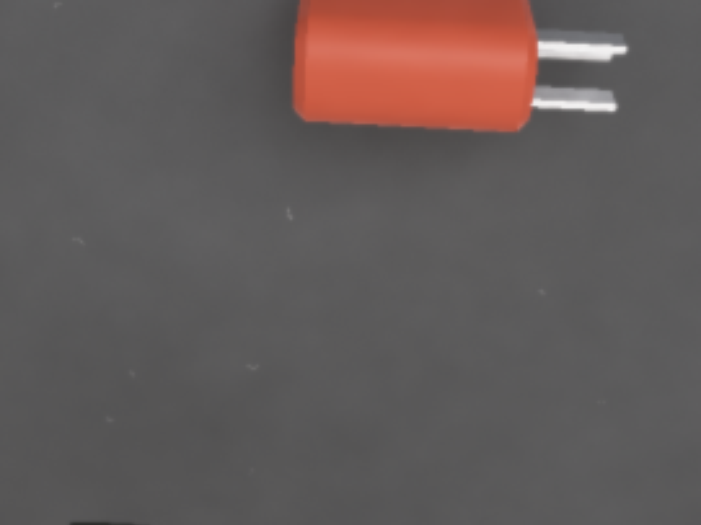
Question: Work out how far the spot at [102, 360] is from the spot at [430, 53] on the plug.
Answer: About 13.7 centimetres.

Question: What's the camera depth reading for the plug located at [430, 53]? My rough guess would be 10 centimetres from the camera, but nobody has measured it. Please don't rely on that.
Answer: Maybe 24.3 centimetres.

